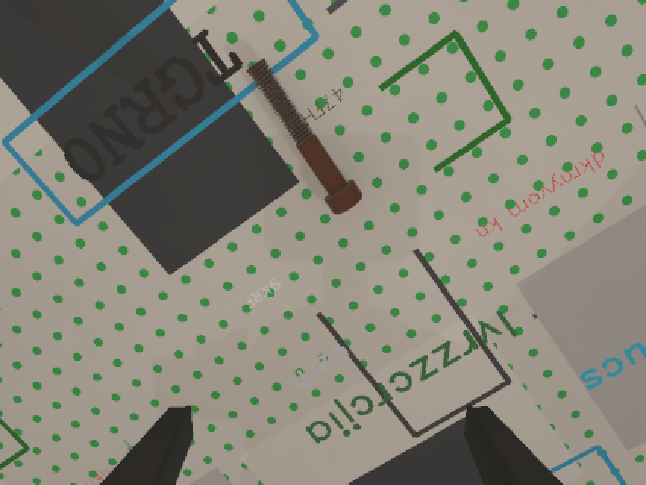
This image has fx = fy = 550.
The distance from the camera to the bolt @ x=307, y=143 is 18 cm.
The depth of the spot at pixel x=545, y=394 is 22 cm.
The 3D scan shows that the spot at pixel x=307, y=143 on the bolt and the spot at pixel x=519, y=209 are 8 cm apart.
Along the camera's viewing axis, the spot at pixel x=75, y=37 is 18 cm out.
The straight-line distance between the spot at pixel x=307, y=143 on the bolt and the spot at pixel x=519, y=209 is 8 cm.
